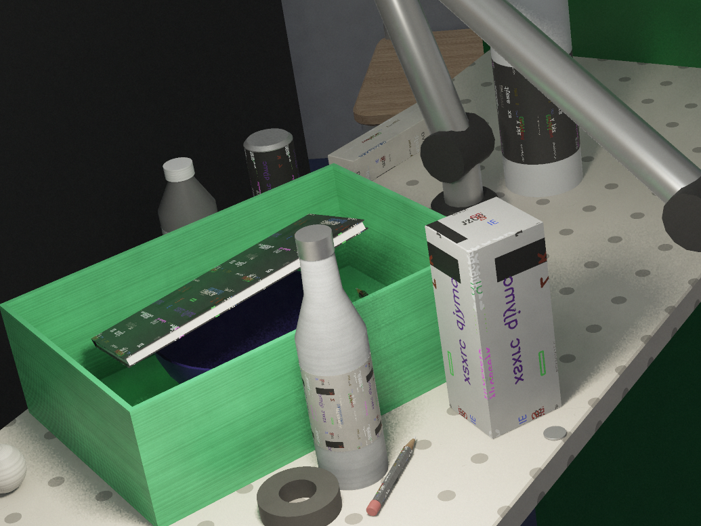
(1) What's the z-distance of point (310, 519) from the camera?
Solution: about 1.34 metres
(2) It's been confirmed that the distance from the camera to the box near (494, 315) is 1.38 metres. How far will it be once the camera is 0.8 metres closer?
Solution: 0.58 metres
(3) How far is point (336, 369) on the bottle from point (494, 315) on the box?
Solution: about 0.15 metres
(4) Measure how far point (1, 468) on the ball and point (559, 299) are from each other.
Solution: about 0.56 metres
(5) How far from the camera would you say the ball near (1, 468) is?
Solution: about 1.44 metres
